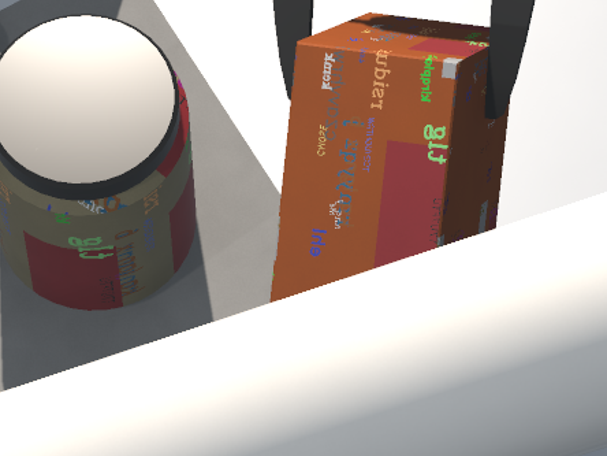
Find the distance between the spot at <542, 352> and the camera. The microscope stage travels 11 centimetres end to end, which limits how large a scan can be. 102 centimetres
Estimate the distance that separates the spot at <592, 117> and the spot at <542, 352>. 79.6 centimetres
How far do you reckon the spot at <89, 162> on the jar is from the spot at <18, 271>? 11.9 centimetres
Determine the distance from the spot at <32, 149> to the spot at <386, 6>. 23.8 centimetres
